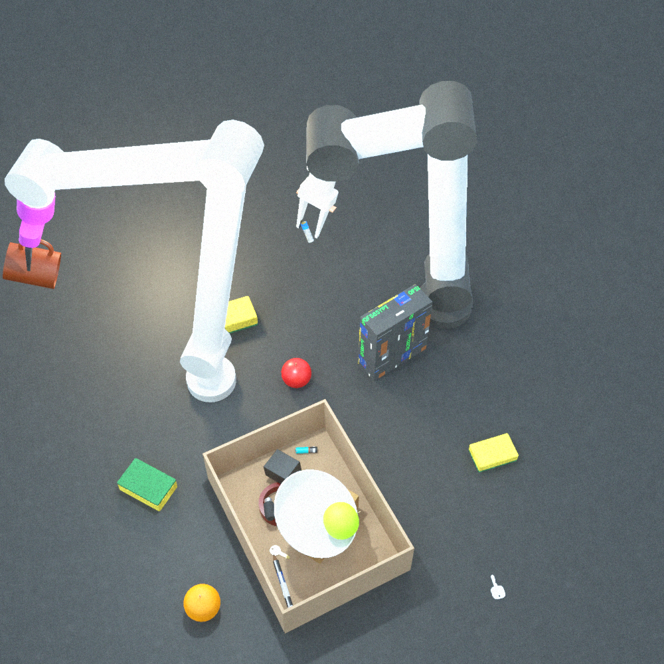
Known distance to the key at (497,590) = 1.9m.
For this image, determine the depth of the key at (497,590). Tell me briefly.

1.9m.

